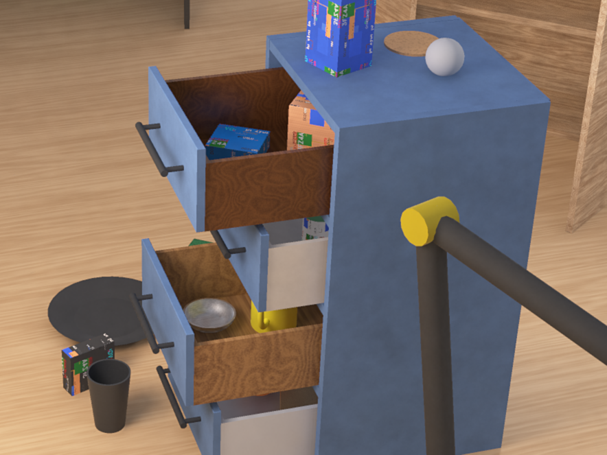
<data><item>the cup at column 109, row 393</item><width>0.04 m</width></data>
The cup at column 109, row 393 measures 0.04 m across.
